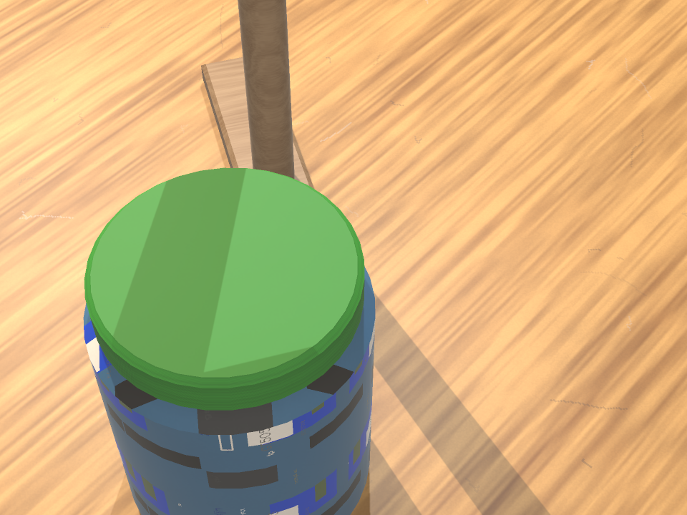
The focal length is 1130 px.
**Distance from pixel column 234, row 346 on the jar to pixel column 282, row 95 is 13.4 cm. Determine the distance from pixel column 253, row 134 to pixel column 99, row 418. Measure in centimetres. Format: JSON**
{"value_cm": 10.7}

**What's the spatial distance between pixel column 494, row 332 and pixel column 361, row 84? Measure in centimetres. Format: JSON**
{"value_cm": 12.8}

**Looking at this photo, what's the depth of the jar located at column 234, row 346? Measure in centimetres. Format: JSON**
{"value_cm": 25.6}

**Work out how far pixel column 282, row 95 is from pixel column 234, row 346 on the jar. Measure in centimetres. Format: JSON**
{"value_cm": 13.4}

